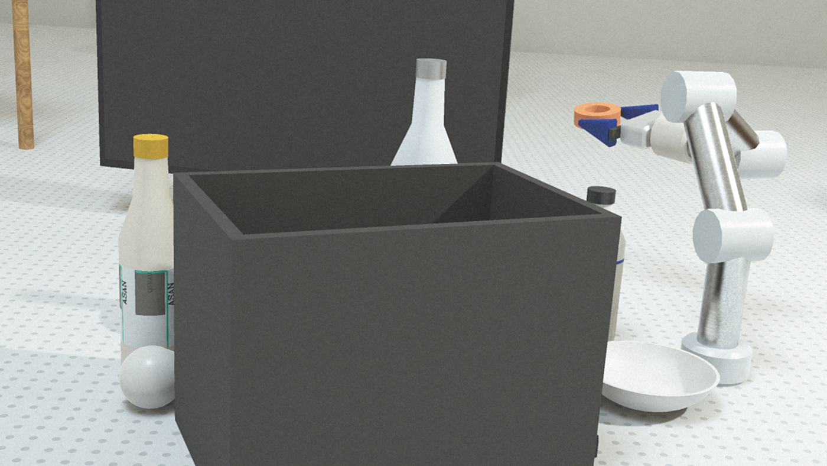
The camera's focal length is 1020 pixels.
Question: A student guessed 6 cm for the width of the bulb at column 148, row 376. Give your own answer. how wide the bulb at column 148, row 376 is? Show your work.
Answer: Distance from the camera ~ 88.9 cm
Edges: (119, 377), (173, 376)
Size in the image = sqrt((173 - 119)**2 + (377 - 376)**2) = 54 px
Real size = distance from the camera * size in the image / focal length = 88.9 * 54 / 1020 = 4.7 cm
